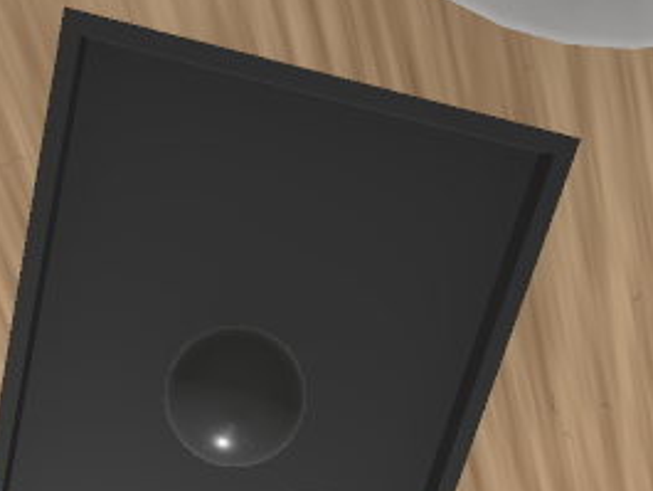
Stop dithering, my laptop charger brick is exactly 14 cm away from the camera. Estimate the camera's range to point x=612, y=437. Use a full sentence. Measured from the camera, point x=612, y=437 is 29 cm away.
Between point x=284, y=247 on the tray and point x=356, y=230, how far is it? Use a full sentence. The 3D distance between point x=284, y=247 on the tray and point x=356, y=230 comes to 2 cm.
